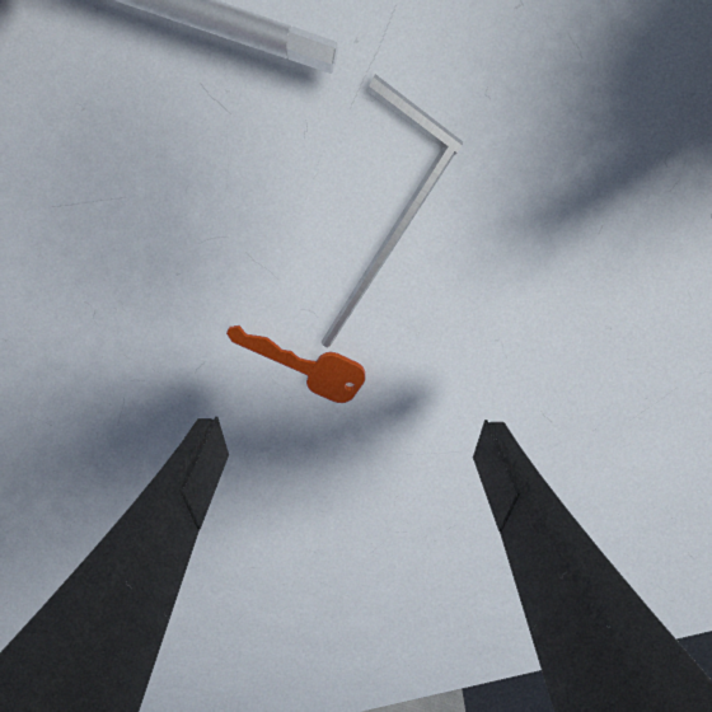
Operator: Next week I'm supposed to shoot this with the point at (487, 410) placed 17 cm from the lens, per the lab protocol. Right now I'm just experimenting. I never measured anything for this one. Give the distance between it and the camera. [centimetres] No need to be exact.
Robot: 14
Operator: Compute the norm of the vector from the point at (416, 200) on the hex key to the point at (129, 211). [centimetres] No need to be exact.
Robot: 9
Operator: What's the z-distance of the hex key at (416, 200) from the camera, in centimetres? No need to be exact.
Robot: 10
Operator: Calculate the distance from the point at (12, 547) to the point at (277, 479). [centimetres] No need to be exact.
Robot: 20
